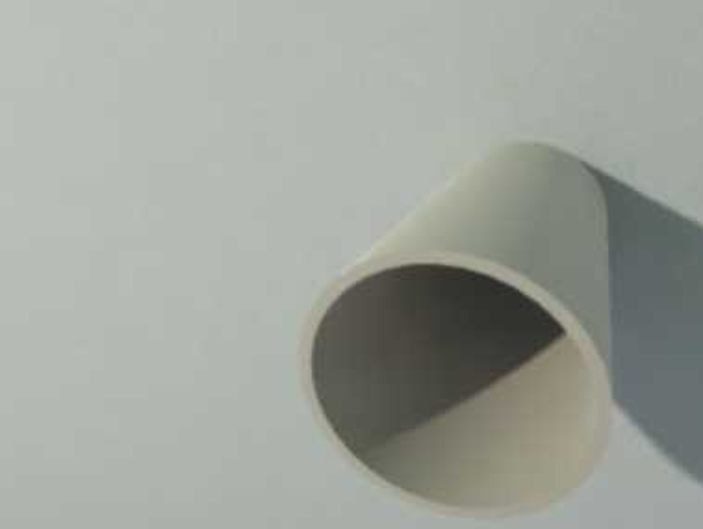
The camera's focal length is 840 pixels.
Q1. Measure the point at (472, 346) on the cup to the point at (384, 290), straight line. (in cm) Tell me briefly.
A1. Roughly 3.5 centimetres.

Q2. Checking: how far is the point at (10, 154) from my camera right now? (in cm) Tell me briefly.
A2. Maybe 31.6 centimetres.

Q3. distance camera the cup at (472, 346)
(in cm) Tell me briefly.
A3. Roughly 23.4 centimetres.

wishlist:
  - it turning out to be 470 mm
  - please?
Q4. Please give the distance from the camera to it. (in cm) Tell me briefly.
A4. It's 23.4 centimetres away.

